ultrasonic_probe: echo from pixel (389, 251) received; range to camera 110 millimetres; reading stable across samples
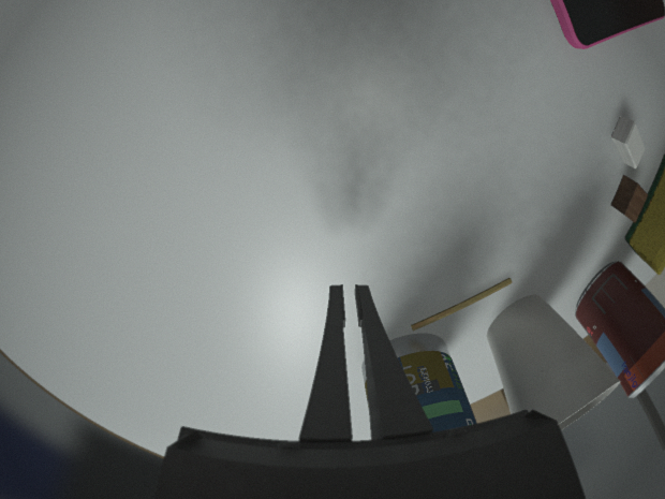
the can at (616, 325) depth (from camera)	110 millimetres
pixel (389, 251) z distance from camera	110 millimetres
